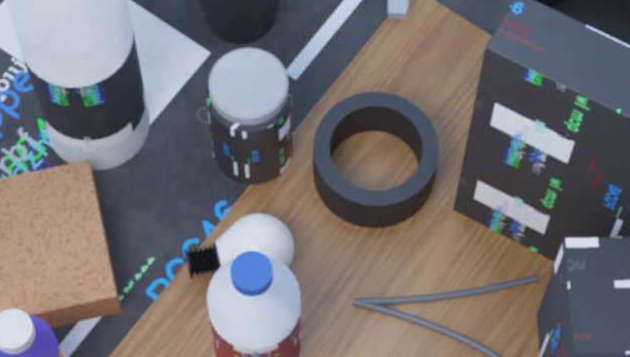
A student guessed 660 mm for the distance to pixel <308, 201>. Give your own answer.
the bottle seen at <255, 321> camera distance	1257 mm
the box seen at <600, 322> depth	1233 mm
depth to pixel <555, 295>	1308 mm
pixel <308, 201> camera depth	1452 mm
